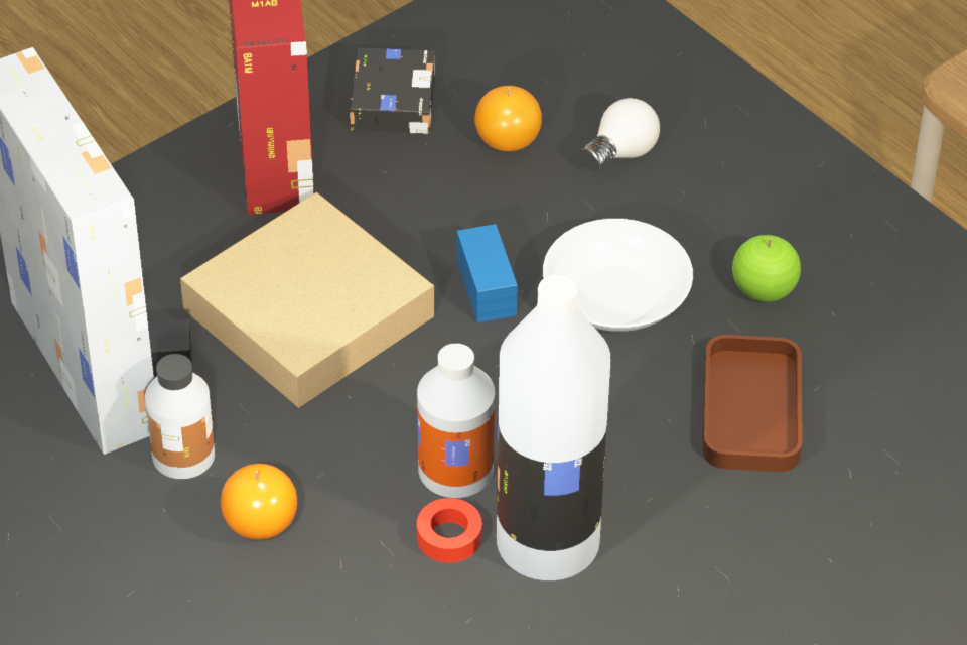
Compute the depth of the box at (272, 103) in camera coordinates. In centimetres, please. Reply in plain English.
Approximately 266 centimetres.

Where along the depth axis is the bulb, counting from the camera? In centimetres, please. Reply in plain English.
Maybe 277 centimetres.

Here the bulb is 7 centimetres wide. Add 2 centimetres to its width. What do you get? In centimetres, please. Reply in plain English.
That comes to 9 centimetres.

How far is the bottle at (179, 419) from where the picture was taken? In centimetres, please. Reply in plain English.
The depth is 264 centimetres.

